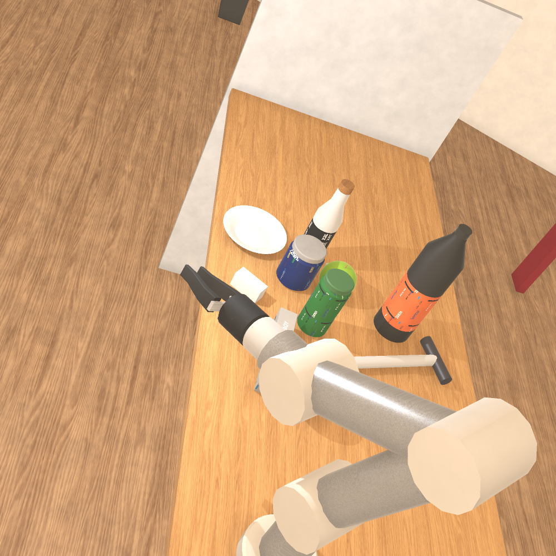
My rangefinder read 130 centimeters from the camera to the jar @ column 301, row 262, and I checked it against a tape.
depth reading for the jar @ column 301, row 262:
130 centimeters
